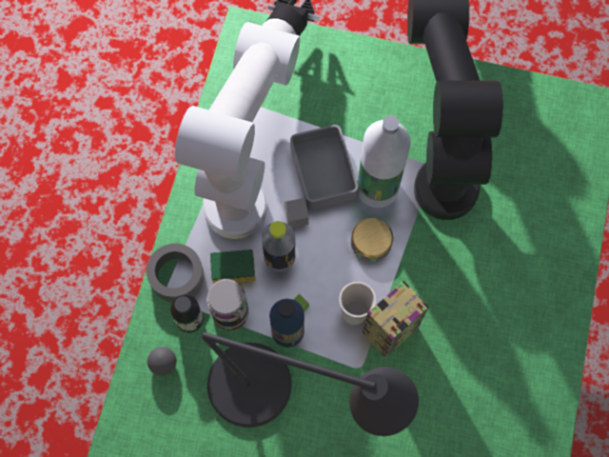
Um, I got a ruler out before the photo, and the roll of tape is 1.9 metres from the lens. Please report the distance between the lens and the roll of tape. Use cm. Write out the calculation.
Depth ≈ 190.0 cm (from the question)
There's nothing to calculate: the depth is 190.0 cm.
